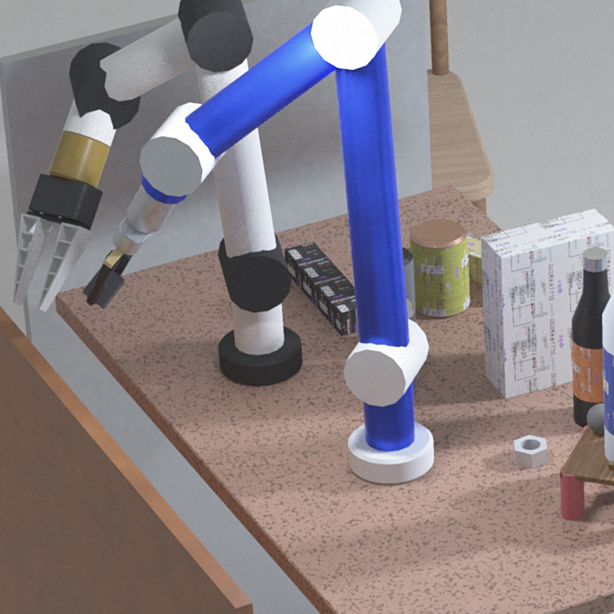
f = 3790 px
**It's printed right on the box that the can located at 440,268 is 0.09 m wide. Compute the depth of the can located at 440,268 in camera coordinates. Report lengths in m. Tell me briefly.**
6.22 m from the camera.

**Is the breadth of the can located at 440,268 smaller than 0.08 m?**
No.

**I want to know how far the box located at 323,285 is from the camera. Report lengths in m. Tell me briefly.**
Depth: 6.29 m.

